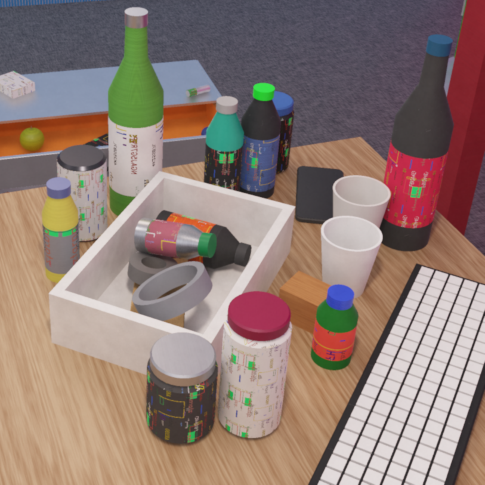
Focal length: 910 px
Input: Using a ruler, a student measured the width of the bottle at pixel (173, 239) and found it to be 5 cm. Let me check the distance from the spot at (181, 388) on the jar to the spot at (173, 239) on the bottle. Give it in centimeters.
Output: roughly 28.9 cm
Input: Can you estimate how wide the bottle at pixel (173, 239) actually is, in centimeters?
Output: 5 cm
